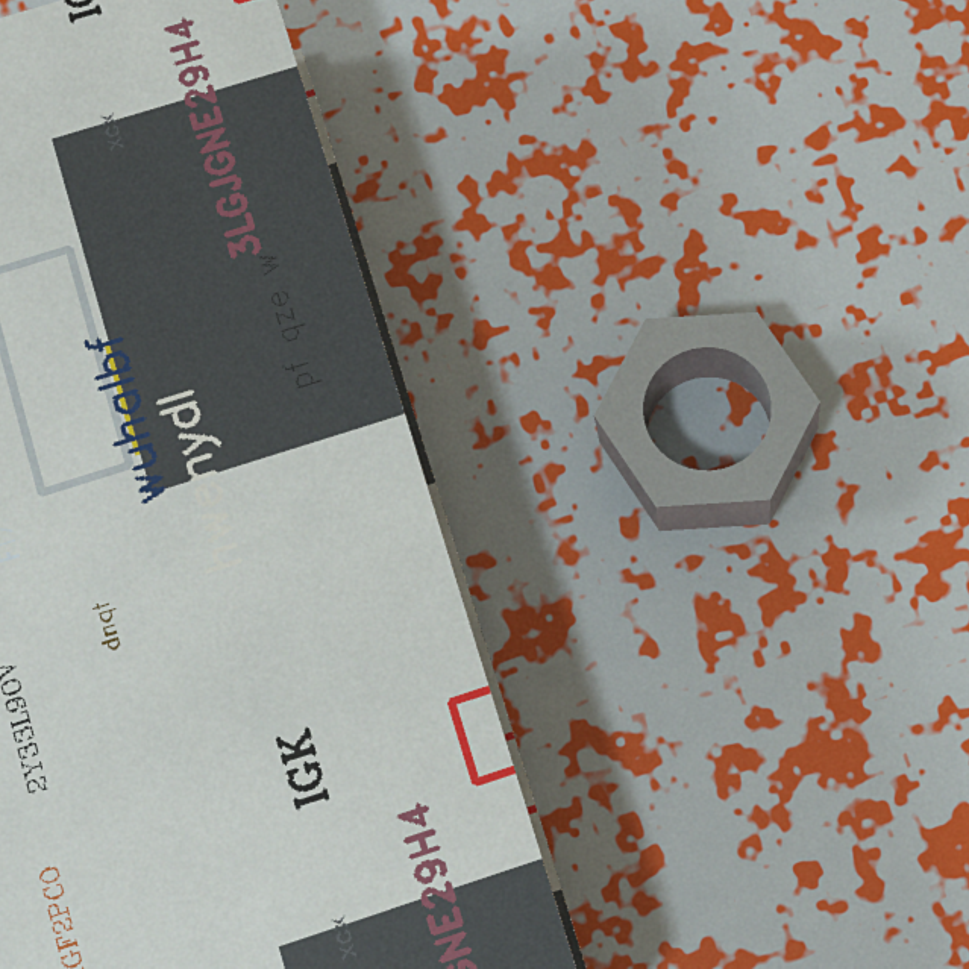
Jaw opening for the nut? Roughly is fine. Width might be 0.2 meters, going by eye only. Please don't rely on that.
Approximately 0.03 meters
